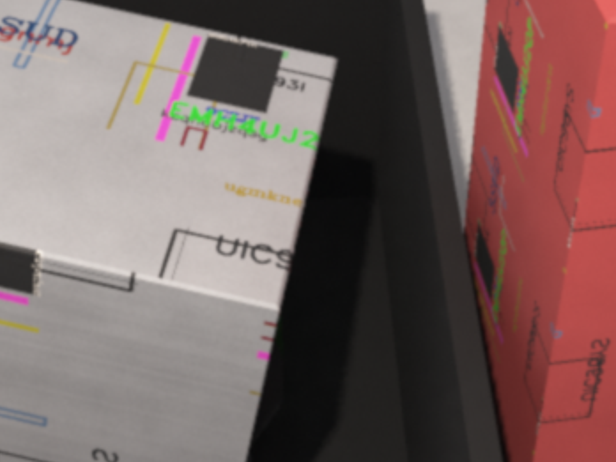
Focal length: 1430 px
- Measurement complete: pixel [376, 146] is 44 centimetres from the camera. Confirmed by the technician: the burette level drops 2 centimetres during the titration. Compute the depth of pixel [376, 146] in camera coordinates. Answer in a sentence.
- The depth is 44 centimetres.
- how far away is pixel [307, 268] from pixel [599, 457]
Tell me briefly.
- Straight line: 16 centimetres.
